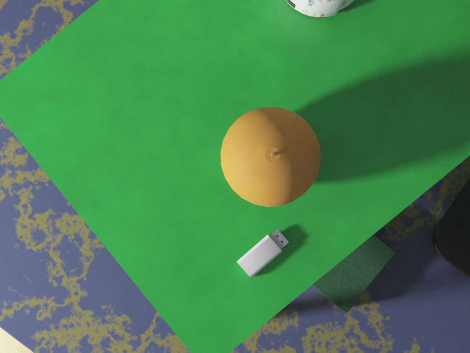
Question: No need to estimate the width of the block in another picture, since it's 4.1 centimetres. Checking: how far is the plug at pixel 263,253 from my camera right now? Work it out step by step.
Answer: Real size ≈ 1.8 cm
Endpoints: (256, 244), (270, 260)
Apparent size = √((270 − 256)² + (260 − 244)²) = 21 px
Focal length ≈ 910 px
Distance from the camera = focal length × real size / apparent size = 910 × 1.8 / 21 = 78.0 cm
